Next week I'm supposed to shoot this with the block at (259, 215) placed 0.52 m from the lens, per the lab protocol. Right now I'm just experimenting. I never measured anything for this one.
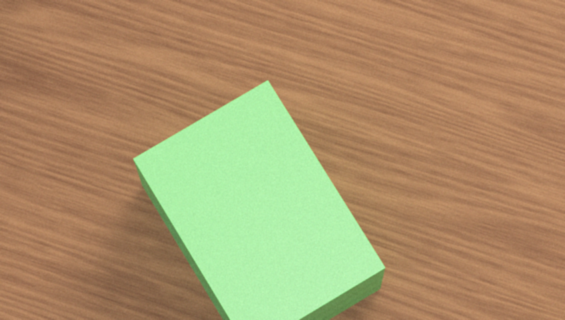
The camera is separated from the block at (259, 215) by 0.65 m.
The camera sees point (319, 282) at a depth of 0.64 m.
